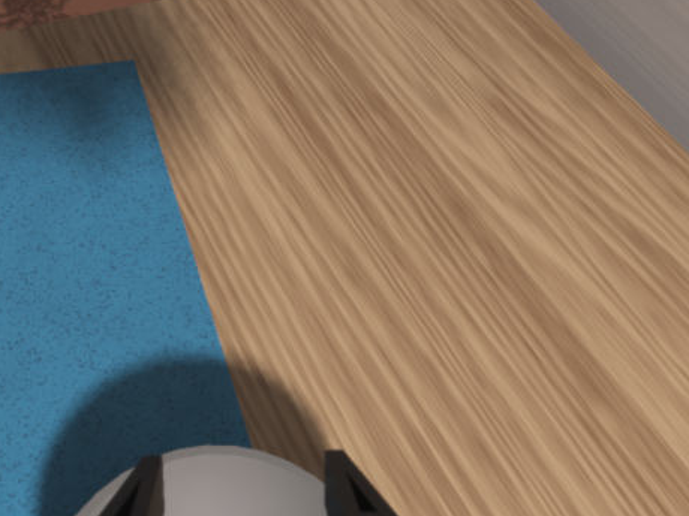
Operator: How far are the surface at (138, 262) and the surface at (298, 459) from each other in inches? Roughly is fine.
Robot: about 4 inches
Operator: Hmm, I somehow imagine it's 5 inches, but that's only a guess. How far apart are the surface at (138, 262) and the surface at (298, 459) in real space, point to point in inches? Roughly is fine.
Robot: about 4 inches
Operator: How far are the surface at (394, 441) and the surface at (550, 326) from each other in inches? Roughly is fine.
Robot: about 4 inches
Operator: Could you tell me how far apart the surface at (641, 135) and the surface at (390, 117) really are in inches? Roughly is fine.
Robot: about 6 inches
